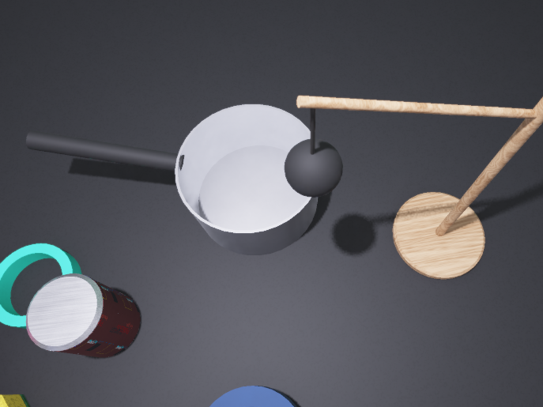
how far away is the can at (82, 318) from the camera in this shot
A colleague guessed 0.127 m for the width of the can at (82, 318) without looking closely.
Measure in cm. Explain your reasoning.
Physical size ~ 7.5 cm
Edge pixels: (78, 354), (88, 277)
Size in pixels = sqrt((88 - 78)**2 + (354 - 277)**2) = 78 px
Focal length ~ 420 px
Distance = focal length * physical size / size in pixels = 420 * 7.5 / 78 = 40.4 cm
